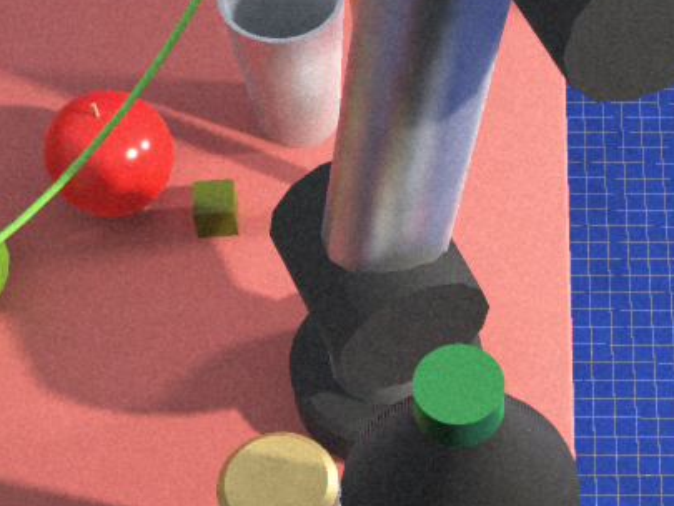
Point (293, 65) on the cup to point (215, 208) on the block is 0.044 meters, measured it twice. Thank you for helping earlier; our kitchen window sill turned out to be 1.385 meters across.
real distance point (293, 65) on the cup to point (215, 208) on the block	0.044 meters
